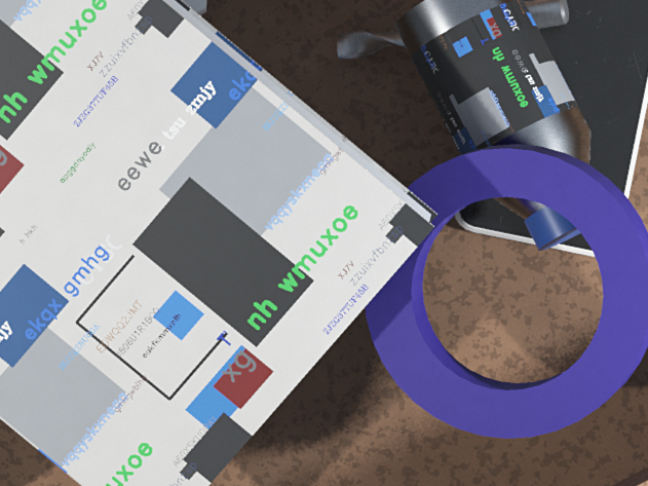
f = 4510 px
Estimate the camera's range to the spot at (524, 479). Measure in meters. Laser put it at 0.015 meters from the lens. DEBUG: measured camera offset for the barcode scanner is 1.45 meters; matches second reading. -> 0.015 meters can't be right. It looks like about 1.85 meters.
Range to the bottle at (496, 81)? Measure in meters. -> Roughly 1.79 meters
